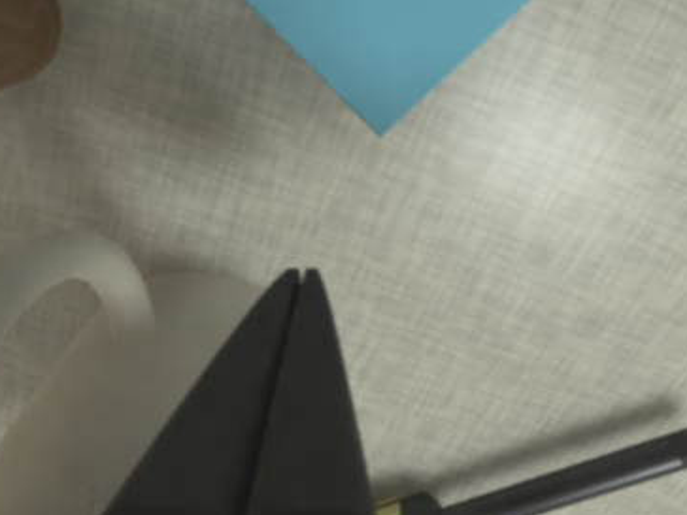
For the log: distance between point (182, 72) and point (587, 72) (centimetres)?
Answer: 9.7 centimetres.
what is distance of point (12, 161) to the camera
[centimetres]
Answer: 14 centimetres.
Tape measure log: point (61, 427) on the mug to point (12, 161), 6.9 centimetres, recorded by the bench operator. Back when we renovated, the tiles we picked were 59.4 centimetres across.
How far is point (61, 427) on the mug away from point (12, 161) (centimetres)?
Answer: 6.9 centimetres.
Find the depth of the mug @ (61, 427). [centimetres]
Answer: 10.1 centimetres.
